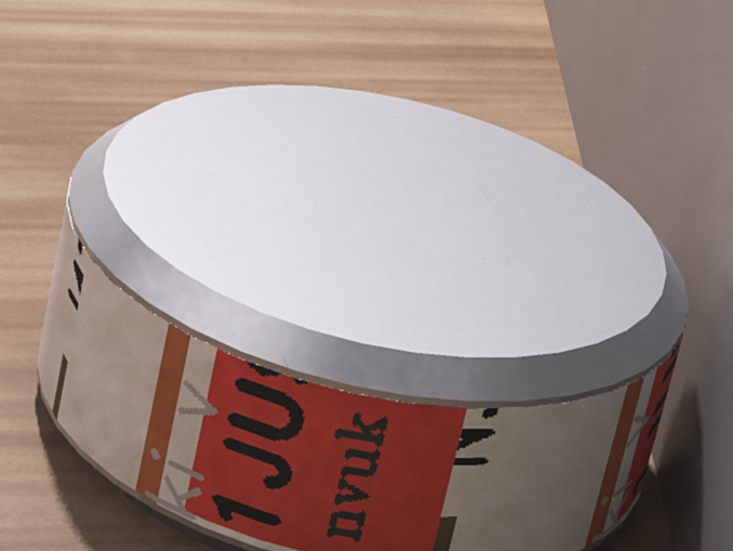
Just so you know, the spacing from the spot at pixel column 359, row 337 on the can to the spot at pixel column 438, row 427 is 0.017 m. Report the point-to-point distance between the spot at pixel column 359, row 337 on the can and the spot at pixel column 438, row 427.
0.017 m
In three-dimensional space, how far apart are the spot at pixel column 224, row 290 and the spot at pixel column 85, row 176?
0.04 m
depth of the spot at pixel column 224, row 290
0.515 m
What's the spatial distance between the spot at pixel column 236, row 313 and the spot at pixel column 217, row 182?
0.039 m
